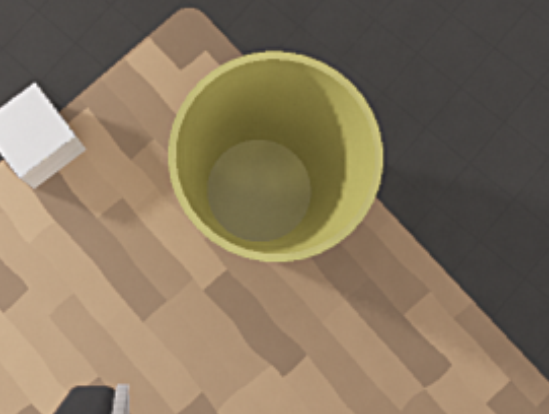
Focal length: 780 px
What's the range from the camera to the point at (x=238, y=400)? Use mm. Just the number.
393

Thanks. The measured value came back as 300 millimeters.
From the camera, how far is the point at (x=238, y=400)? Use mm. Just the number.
300

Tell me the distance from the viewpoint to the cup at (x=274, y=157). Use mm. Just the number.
310

